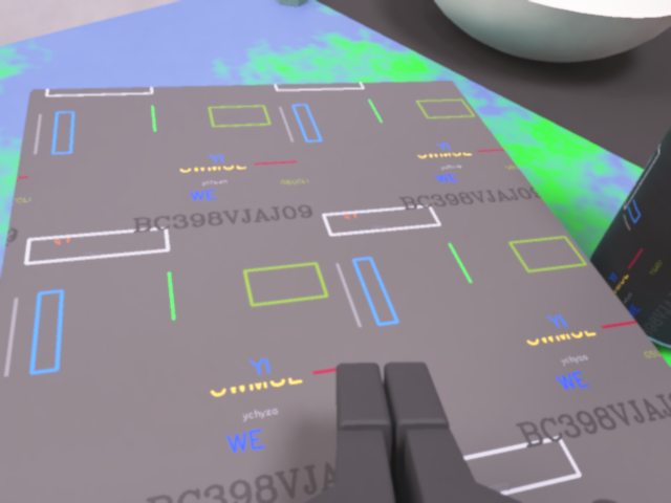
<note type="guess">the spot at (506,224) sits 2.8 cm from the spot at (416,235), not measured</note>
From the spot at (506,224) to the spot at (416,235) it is 3.2 cm.
